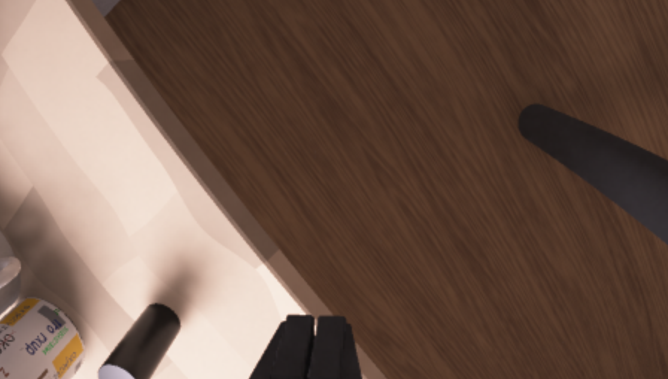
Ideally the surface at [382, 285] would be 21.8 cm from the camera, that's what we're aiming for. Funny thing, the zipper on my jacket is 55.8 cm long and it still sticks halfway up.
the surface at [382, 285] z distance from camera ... 114.2 cm
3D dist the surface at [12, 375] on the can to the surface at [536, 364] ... 128.7 cm
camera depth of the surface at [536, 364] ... 117.7 cm
